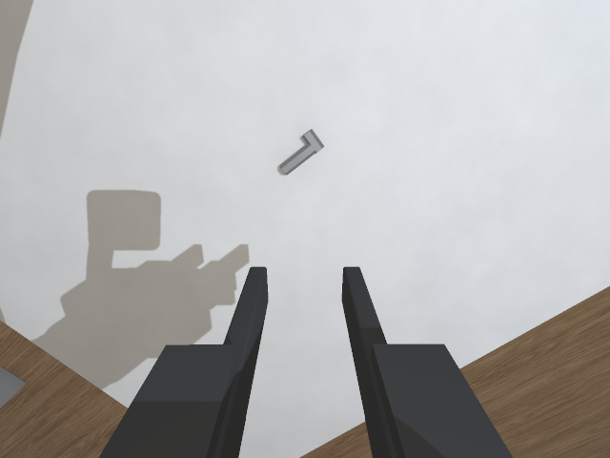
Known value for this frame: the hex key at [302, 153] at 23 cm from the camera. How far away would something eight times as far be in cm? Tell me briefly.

That would be 184 cm.

